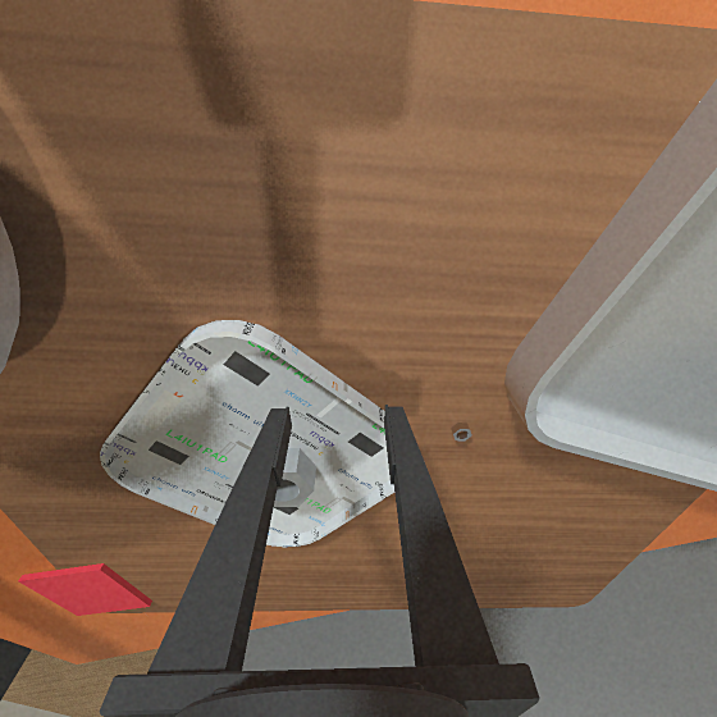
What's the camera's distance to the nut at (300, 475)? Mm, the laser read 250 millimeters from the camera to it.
250 millimeters
